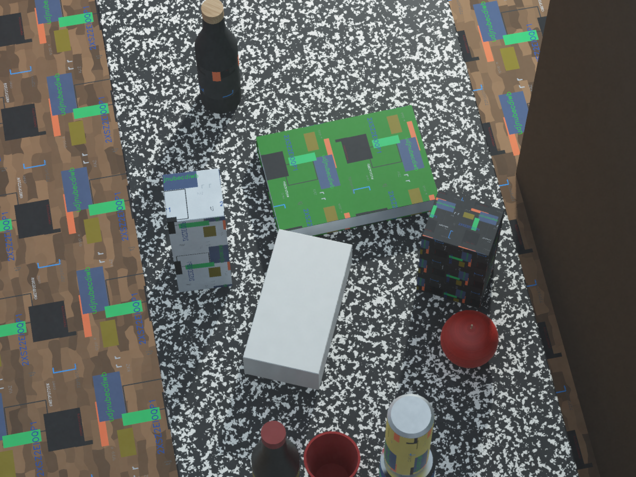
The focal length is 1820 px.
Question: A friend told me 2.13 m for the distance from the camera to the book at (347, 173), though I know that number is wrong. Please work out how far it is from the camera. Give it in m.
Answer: 2.56 m

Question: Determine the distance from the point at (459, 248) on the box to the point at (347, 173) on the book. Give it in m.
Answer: 0.26 m

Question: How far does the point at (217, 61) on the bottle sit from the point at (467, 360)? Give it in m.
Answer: 0.54 m

